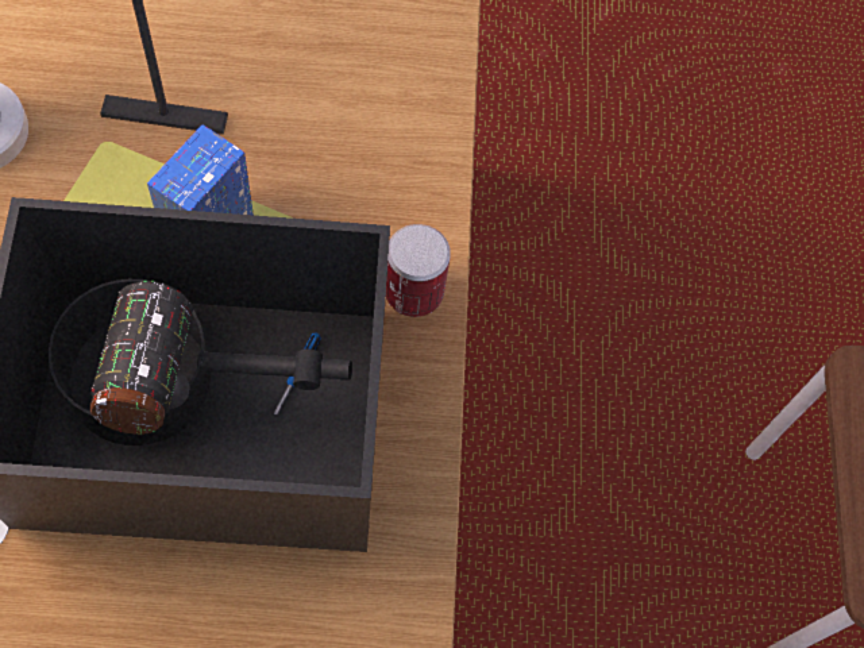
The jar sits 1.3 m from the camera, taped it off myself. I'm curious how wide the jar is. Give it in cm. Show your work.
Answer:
Distance = 130.0 cm, as given
Edge pixels: (105, 348), (178, 366)
Span in the image = sqrt((178 - 105)**2 + (366 - 348)**2) = 75 px
Focal length ~ 1250 px
True span = distance * span in the image / focal length = 130.0 * 75 / 1250 = 7.8 cm
